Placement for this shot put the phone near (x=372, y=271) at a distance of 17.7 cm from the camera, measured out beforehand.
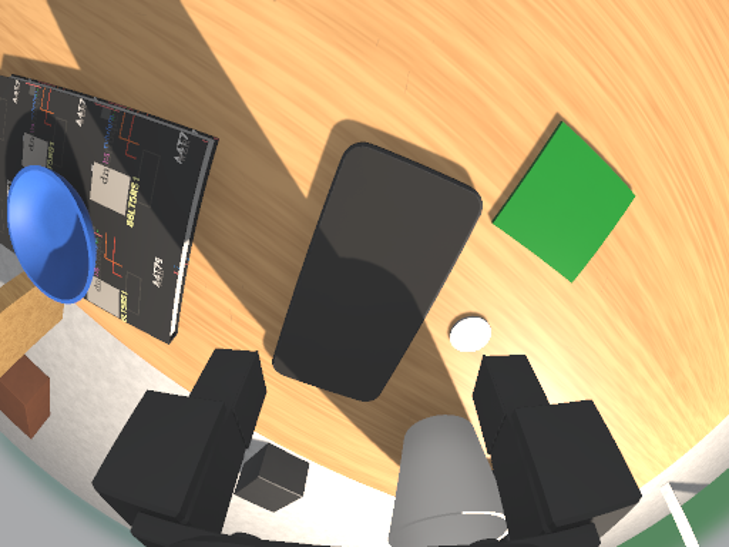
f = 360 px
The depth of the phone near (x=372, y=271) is 17.7 cm.
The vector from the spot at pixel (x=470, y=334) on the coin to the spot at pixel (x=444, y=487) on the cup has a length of 9.1 cm.
